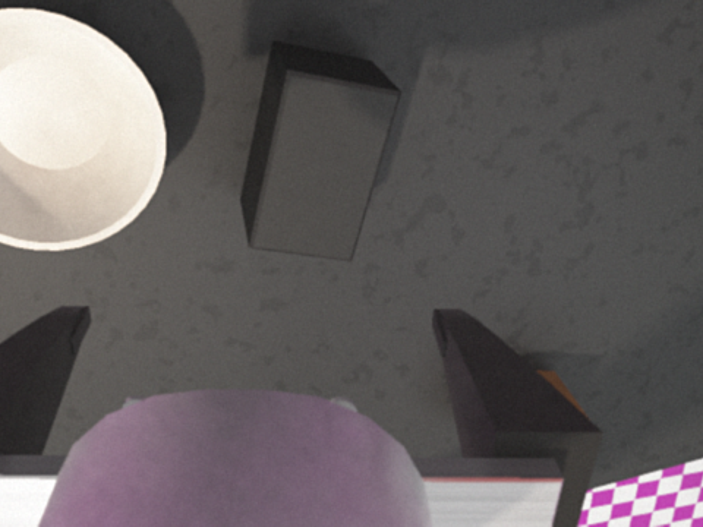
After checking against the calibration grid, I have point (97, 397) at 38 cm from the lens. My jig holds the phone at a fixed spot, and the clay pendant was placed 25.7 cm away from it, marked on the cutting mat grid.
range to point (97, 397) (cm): 38
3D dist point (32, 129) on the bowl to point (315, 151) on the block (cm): 12.5
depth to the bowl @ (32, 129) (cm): 30
